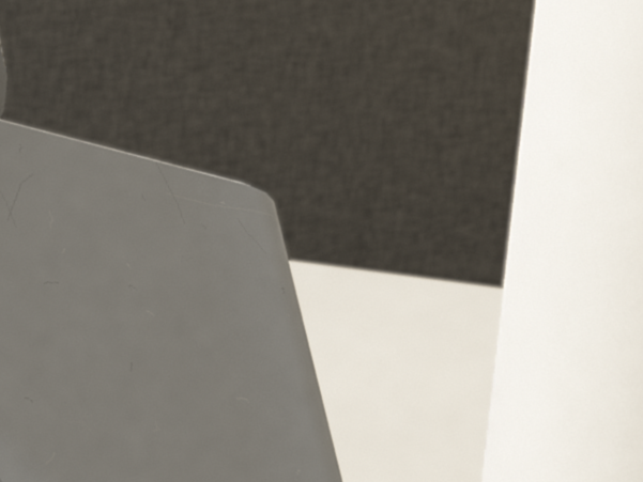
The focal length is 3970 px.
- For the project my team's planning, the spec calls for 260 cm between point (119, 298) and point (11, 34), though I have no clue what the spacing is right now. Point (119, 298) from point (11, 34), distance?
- Straight line: 324.8 cm.
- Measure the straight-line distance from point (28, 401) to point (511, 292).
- It's about 32.6 cm.
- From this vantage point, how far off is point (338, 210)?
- It's about 383.3 cm away.
